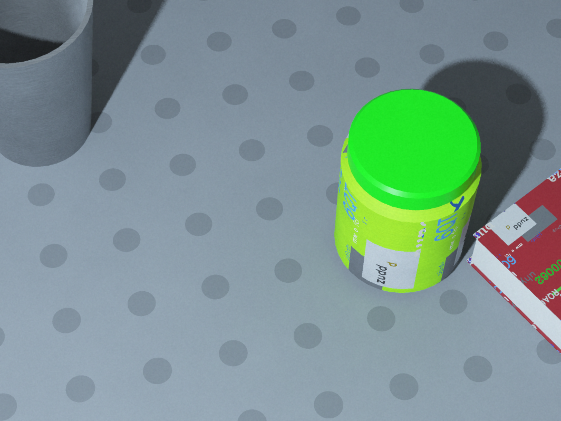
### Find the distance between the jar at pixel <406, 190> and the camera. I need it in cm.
67.6 centimetres

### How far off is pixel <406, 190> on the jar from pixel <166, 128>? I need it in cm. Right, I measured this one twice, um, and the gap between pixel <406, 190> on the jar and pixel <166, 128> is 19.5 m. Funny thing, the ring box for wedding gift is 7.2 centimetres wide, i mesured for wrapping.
About 19.5 centimetres, going by the photo. Is 19.5 m a typo?

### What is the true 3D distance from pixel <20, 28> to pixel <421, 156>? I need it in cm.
25.5 centimetres

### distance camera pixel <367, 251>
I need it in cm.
72.8 centimetres

